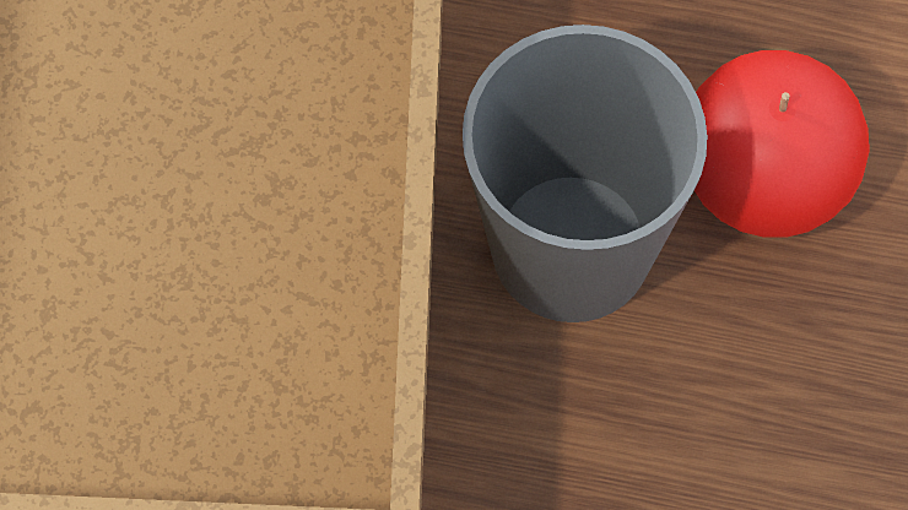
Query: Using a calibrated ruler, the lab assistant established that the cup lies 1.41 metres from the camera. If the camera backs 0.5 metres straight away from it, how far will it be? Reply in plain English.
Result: It works out to 1.91 metres.
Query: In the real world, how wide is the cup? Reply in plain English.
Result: 0.08 metres
